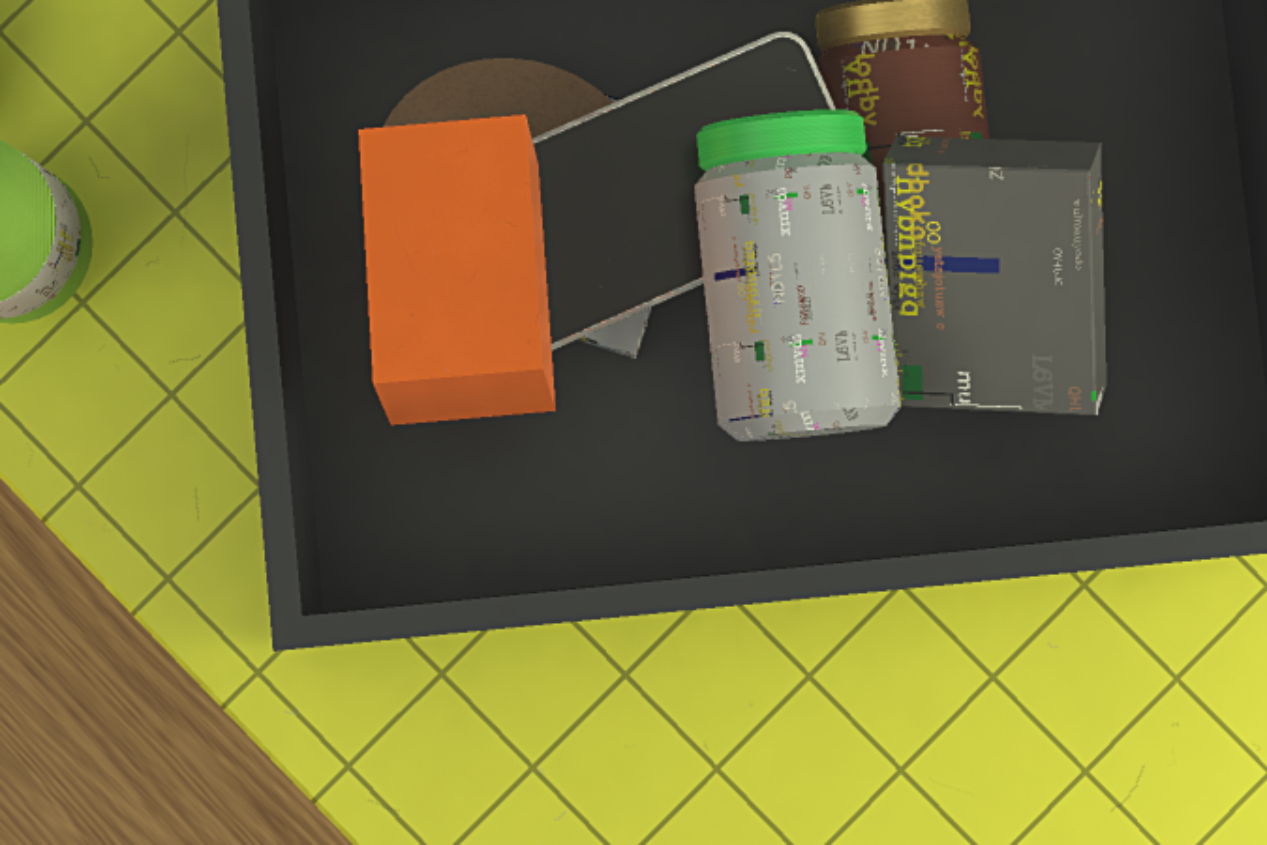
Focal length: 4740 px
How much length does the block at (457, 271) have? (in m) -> 0.1 meters
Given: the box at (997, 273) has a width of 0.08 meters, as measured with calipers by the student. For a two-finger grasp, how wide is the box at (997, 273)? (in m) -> 0.08 meters
